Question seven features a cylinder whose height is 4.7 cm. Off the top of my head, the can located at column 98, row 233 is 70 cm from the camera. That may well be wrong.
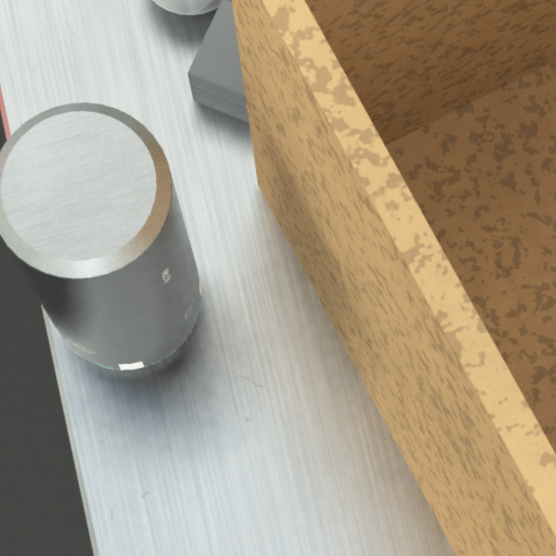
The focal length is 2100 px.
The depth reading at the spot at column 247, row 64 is 60.9 cm.
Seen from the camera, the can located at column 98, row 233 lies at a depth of 59.9 cm.
